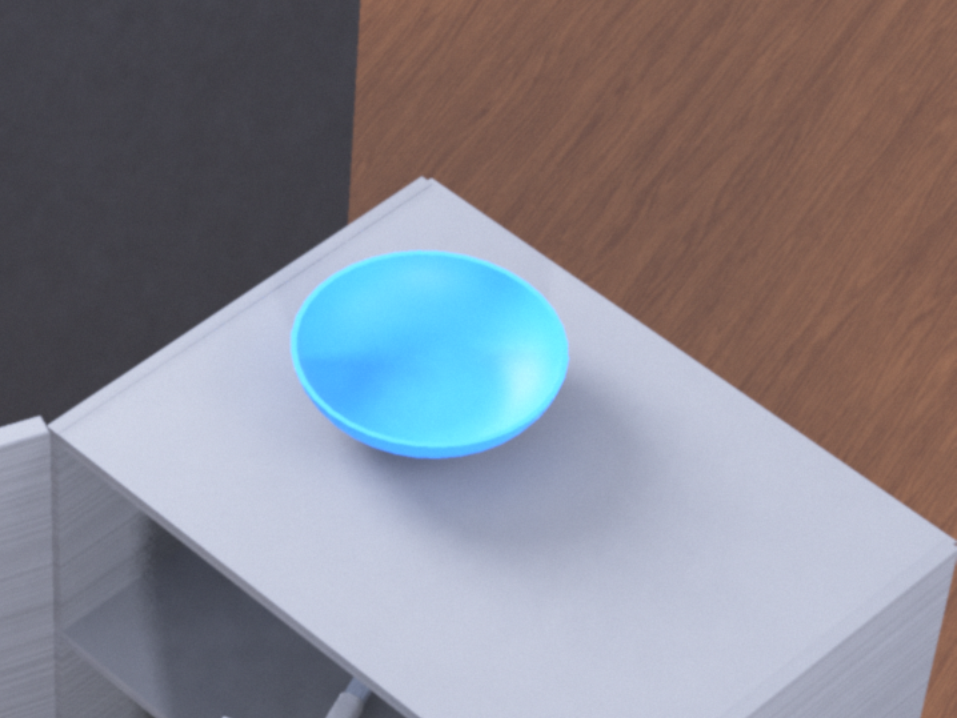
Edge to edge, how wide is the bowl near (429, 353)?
0.15 m.
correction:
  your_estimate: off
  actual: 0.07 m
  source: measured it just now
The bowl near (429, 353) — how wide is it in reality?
0.07 m.
